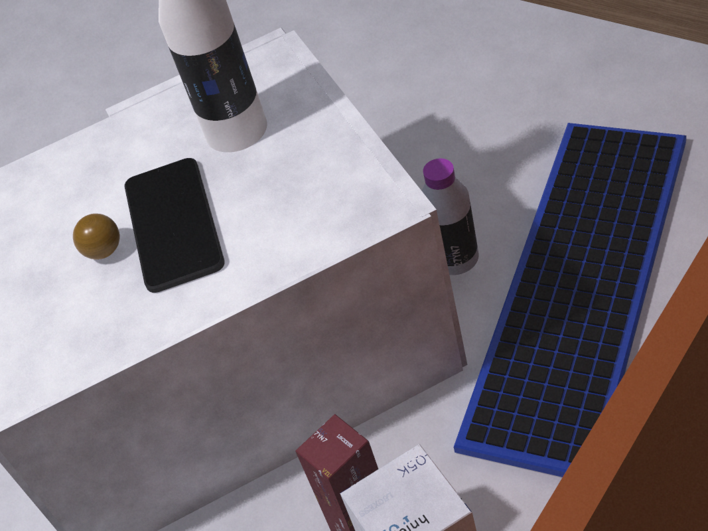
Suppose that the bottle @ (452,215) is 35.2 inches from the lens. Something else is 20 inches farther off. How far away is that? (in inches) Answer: 55.2 inches.
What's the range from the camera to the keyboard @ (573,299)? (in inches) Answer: Around 35.2 inches.
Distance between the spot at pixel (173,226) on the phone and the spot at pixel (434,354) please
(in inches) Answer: Around 8.7 inches.
